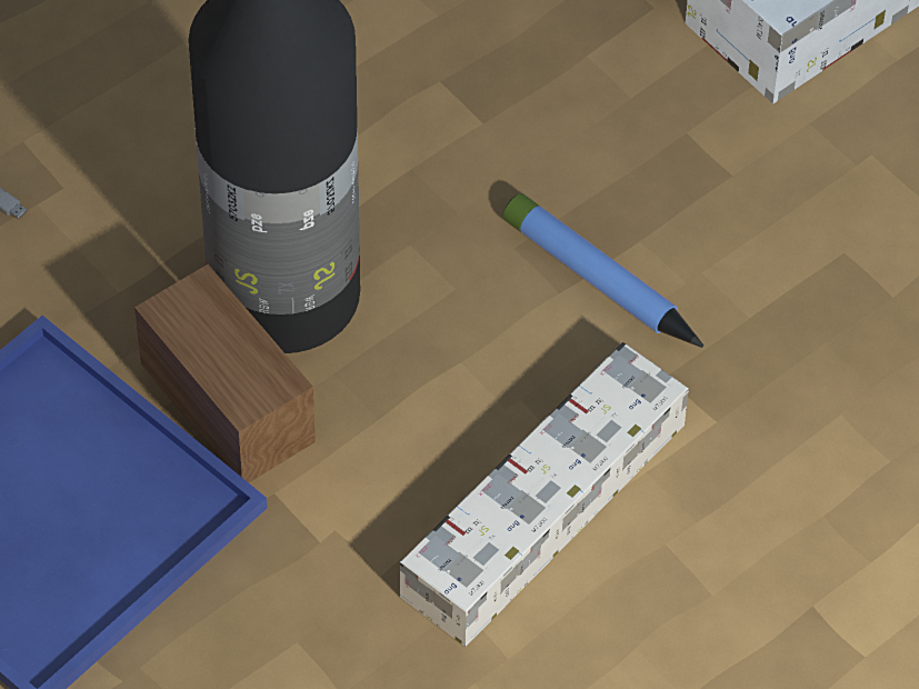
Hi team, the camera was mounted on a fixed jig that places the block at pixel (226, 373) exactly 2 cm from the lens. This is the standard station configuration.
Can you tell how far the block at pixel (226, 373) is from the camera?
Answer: Roughly 1.99 m. The 2 cm figure must have the wrong number or unit.
